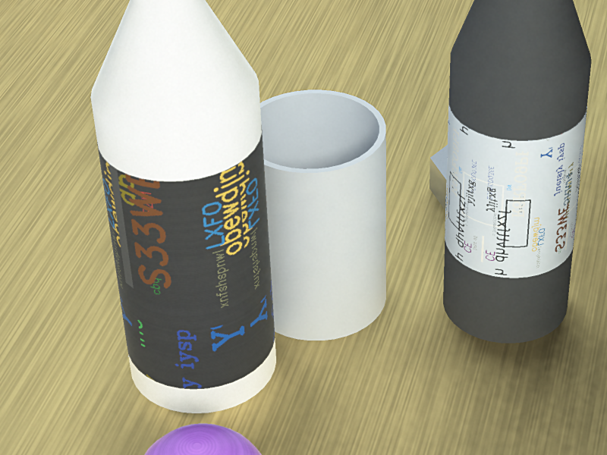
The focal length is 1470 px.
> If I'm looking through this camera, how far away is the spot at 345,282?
67.9 centimeters
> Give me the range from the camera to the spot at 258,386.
66.9 centimeters
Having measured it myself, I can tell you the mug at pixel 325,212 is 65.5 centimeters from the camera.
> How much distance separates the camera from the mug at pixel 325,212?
65.5 centimeters
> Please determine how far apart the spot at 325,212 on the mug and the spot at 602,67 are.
30.1 centimeters
